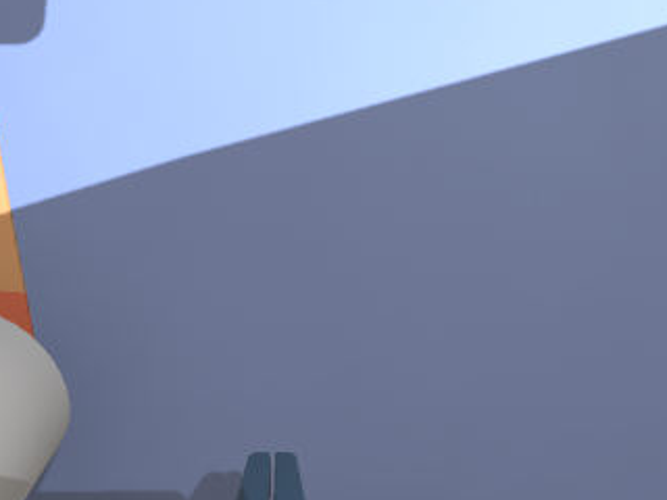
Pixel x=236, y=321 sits 0.147 m from the camera.
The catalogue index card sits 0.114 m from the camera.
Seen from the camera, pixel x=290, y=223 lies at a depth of 0.139 m.
